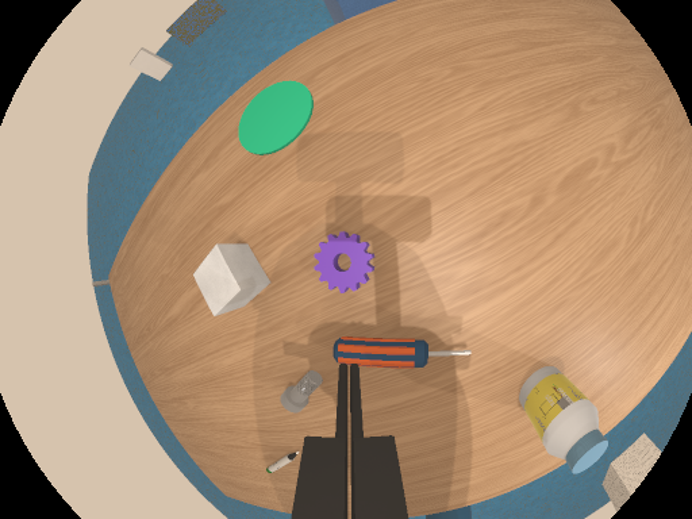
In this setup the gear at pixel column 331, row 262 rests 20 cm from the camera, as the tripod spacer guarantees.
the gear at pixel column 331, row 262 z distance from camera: 20 cm
